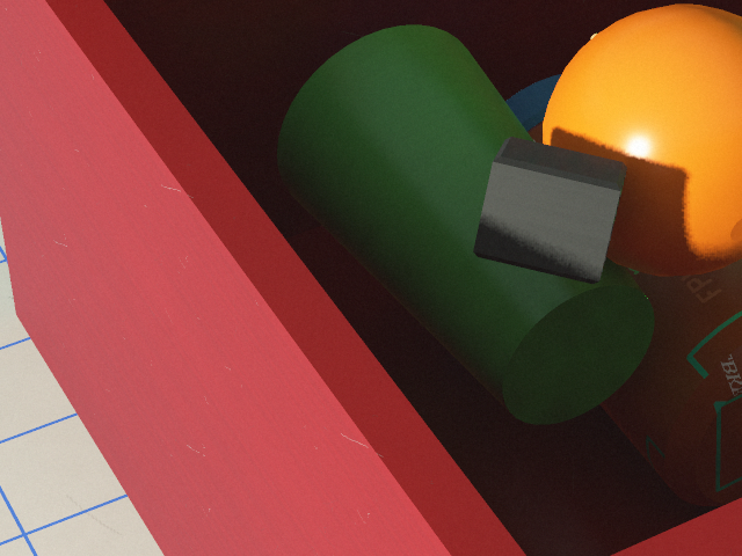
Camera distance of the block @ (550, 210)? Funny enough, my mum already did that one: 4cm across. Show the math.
Real span = 4.0 cm (given)
Edge pixels: (486, 194), (613, 224)
Span in the image = √((613 - 486)² + (224 - 194)²) = 130 px
Focal length ≈ 2330 px
Distance = focal length × real span / span in the image = 2330 × 4.0 / 130 = 71.7 cm
